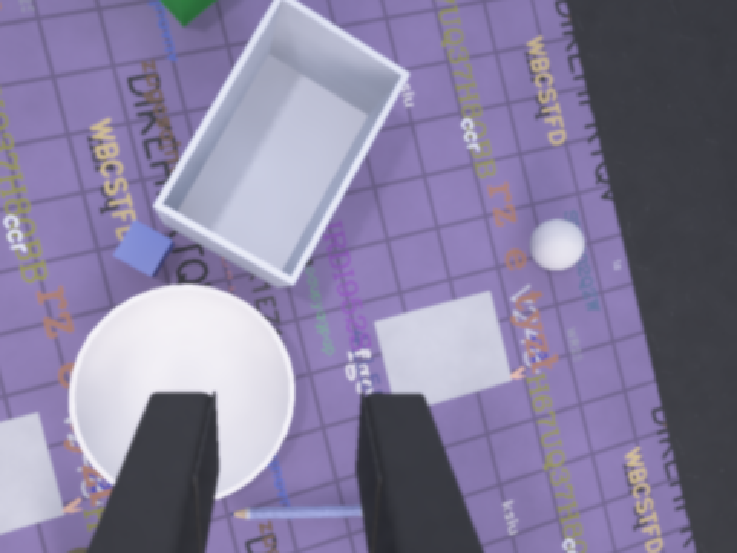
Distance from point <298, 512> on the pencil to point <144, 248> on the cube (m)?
Around 0.222 m

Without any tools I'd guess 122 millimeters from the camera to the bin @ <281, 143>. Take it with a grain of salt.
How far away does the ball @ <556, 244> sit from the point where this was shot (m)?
Around 0.451 m

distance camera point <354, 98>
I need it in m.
Around 0.434 m

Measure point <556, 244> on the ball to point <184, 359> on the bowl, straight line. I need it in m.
Around 0.291 m

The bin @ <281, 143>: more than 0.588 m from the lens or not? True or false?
False

